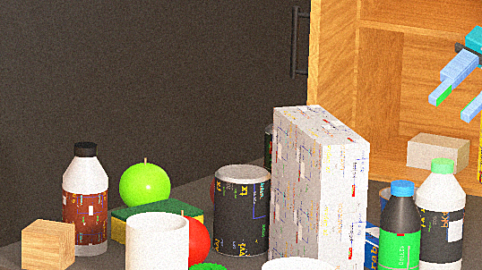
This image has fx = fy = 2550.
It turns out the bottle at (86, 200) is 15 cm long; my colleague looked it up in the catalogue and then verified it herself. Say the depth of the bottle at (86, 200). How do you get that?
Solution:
Real size = 15.0 cm (given)
Endpoints: (84, 141), (84, 256)
Apparent size = 256 - 141 = 115 px
Depth = focal length * real size / apparent size = 2550 * 15.0 / 115 = 332.6 cm
